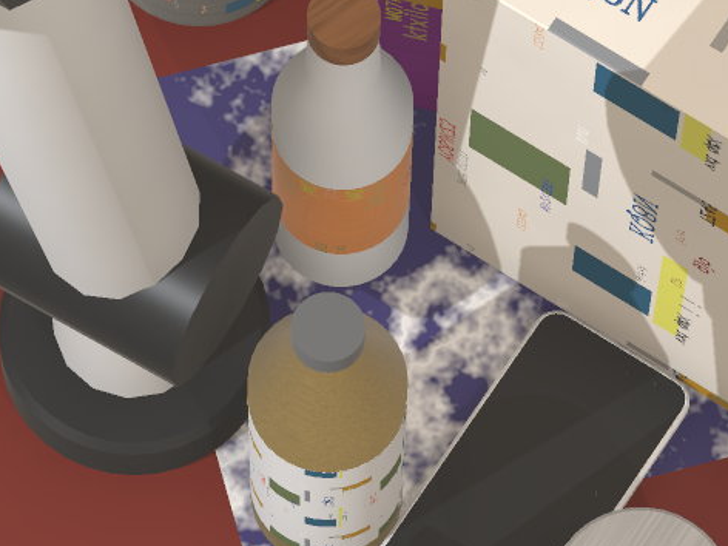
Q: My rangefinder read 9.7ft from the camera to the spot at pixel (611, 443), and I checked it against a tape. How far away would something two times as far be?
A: It works out to 19.4ft.
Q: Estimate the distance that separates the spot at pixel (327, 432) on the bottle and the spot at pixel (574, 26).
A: 0.8ft
